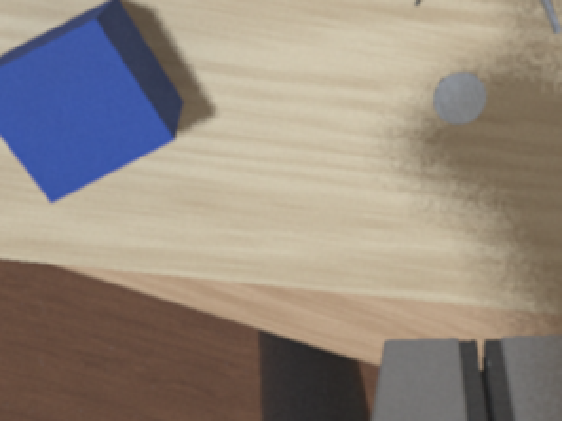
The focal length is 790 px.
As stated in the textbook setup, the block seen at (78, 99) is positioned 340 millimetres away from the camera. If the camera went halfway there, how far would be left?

170 millimetres

